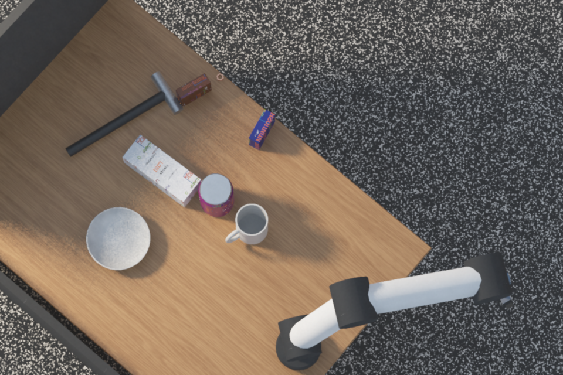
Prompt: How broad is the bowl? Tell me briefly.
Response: It's about 15 centimeters across.

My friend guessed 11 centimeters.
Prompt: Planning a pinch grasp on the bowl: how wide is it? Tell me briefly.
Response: I'd say 15 centimeters.

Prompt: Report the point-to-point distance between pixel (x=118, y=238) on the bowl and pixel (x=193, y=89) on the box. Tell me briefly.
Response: The distance is about 40 centimeters.

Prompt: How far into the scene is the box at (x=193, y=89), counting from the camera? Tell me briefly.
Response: 401 centimeters, roughly.

